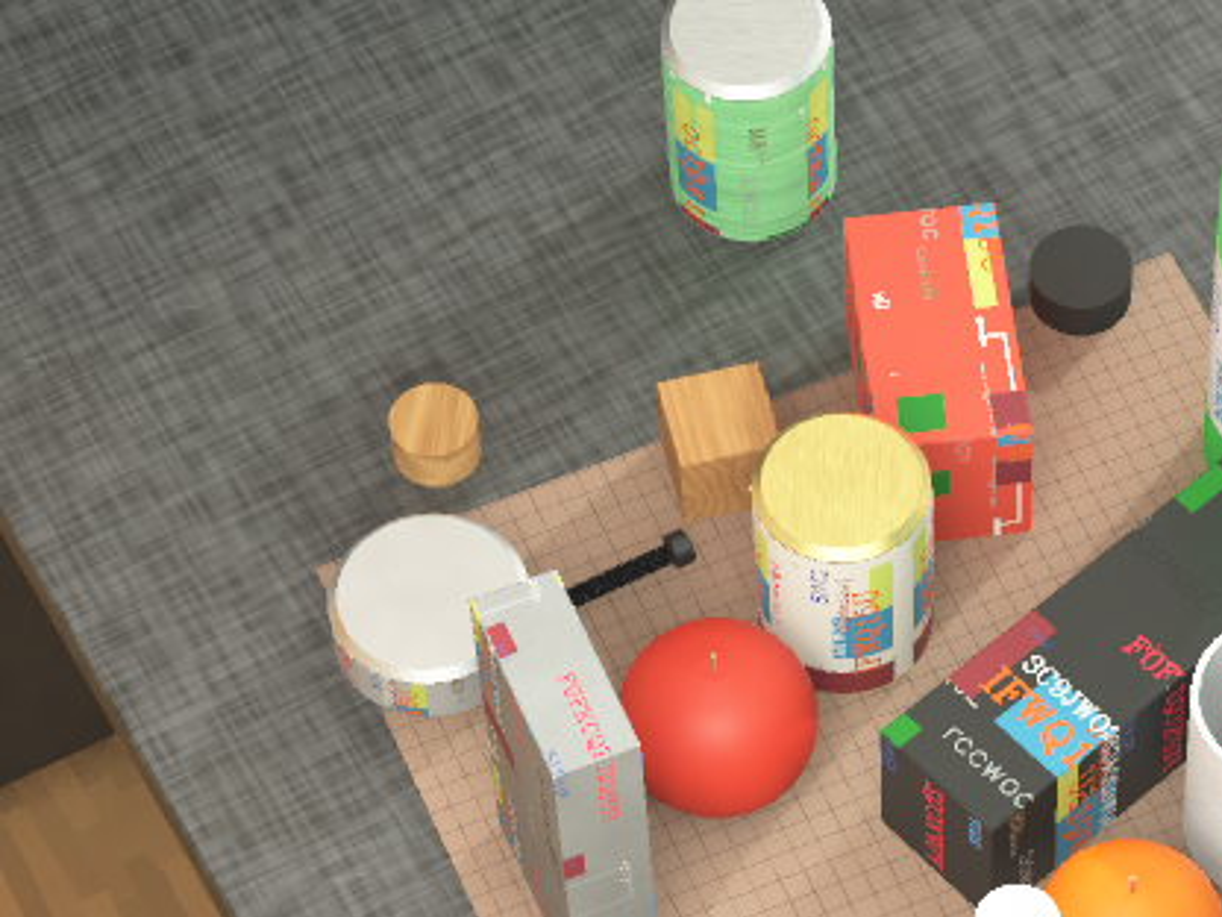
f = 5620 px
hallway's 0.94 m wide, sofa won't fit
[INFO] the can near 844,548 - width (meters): 0.07
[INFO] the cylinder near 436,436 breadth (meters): 0.04
